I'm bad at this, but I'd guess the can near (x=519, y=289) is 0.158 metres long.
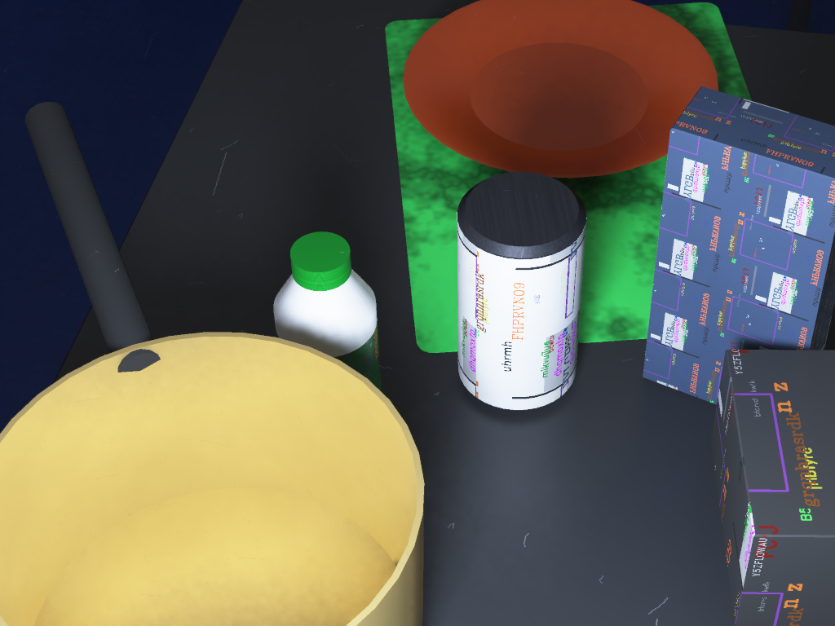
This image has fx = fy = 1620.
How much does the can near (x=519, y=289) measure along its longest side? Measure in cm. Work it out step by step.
Depth ≈ 86.3 cm
Endpoints: (521, 172), (521, 410)
Apparent size = 410 − 172 = 238 px
Physical size = depth × apparent size / focal length = 86.3 × 238 / 1620 = 12.7 cm
